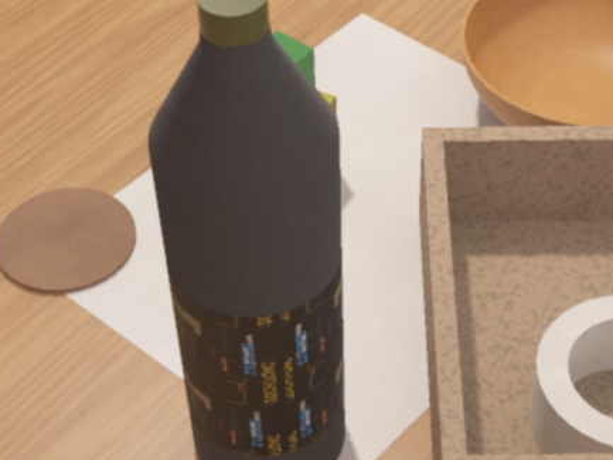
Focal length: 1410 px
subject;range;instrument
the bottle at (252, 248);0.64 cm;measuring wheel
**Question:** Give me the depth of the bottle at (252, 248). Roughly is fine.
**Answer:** Roughly 0.64 m. The 0.64 cm figure must have the wrong number or unit.

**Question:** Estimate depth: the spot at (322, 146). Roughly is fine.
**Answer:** I'd say 0.63 m.

